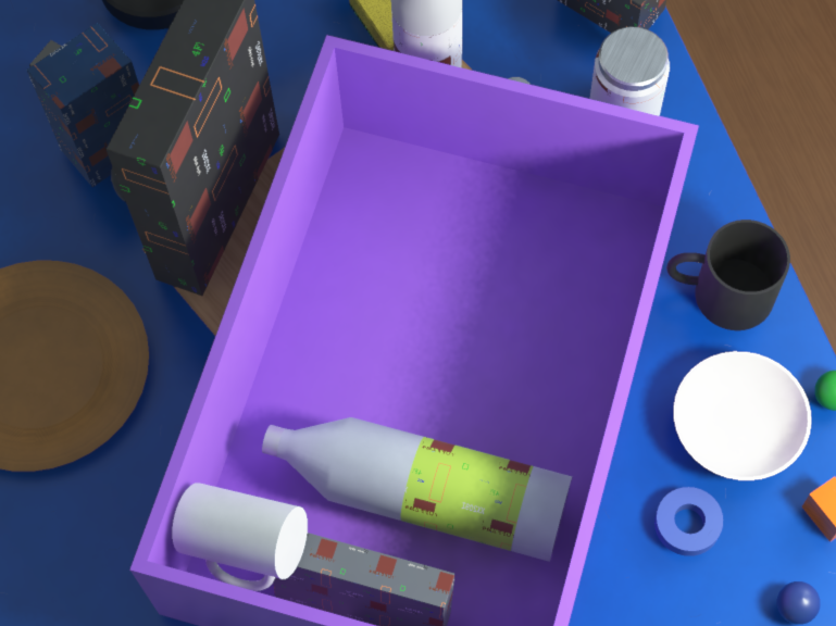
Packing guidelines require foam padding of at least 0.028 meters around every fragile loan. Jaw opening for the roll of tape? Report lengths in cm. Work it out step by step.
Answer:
Depth ≈ 175.2 cm
Edges: (658, 506), (718, 536)
Size in the image = √((718 - 658)² + (536 - 506)²) = 67 px
Focal length ≈ 1720 px
Actual size = depth · size in the image / focal length = 175.2 · 67 / 1720 = 6.8 cm
